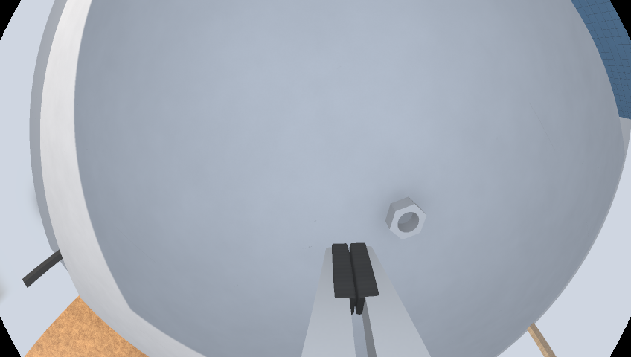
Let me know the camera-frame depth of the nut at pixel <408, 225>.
around 151 millimetres
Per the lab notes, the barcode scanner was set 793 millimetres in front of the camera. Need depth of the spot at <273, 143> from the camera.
around 144 millimetres
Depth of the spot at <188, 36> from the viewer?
around 120 millimetres
